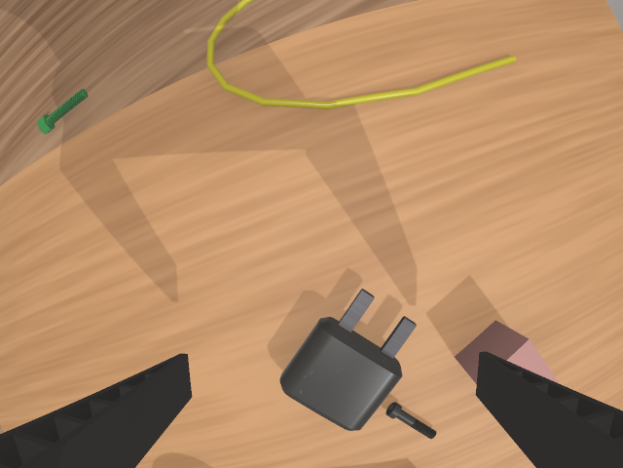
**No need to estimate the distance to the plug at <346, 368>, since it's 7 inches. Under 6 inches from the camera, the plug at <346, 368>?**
No

